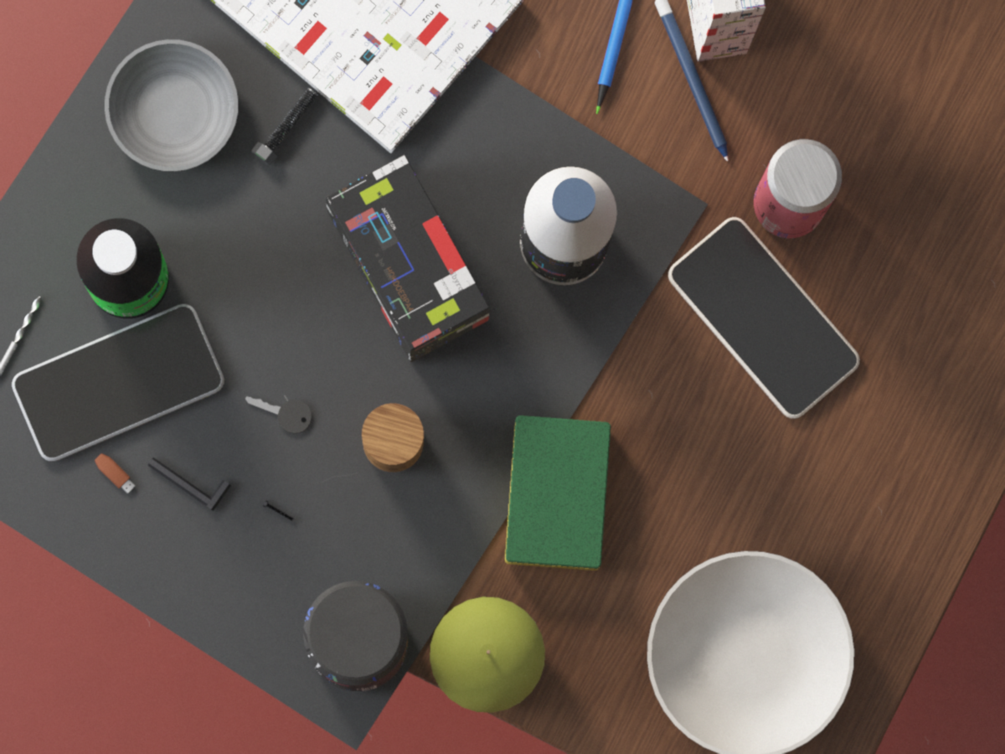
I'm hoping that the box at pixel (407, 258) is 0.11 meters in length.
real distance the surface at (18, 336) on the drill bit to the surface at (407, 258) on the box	0.3 meters
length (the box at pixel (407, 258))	0.14 meters
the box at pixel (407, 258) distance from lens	3.05 meters
